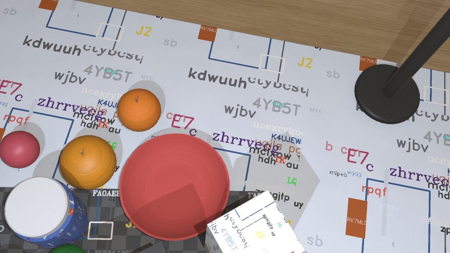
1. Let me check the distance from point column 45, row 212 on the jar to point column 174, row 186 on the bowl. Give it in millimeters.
Somewhere around 183 mm.
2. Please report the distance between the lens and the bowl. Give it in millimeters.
Looks like 647 mm.
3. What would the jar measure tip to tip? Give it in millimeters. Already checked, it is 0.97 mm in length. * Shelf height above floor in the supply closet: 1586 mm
That 0.97 mm doesn't fit this picture. I'd estimate 112 mm.
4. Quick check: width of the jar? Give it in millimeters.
Just about 79 mm.
